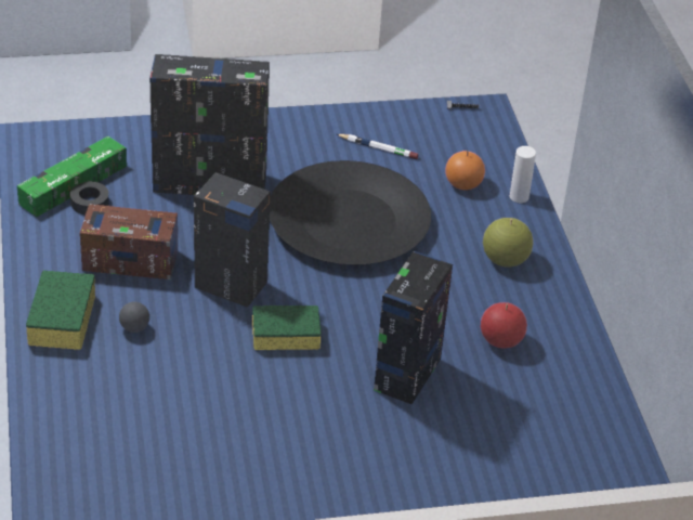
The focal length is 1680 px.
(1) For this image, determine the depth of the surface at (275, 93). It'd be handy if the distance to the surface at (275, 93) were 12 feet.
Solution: Approximately 14.3 feet.
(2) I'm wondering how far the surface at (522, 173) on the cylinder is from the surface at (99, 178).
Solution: I get 2.1 feet.
